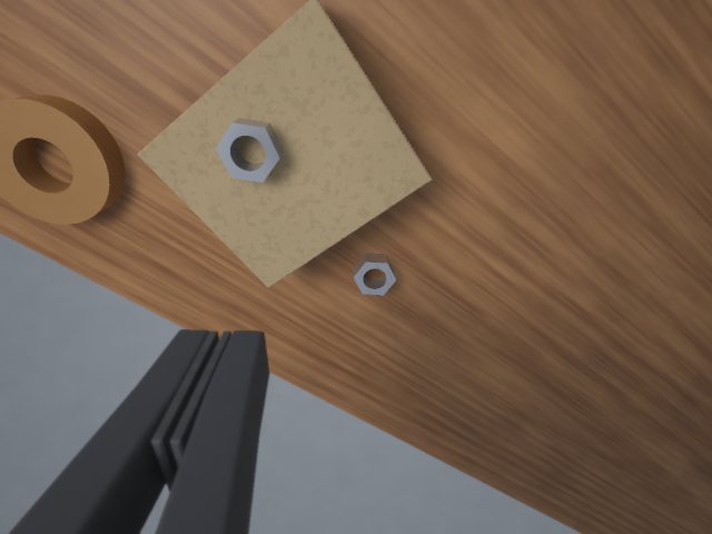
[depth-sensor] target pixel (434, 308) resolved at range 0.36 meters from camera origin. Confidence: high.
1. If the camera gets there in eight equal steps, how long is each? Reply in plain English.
Going by the figure you gave, it's 0.045 meters.
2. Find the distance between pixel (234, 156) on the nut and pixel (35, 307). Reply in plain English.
I get 1.79 meters.
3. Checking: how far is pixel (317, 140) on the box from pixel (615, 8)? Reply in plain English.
0.204 meters
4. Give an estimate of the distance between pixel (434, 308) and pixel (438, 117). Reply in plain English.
Straight line: 0.163 meters.
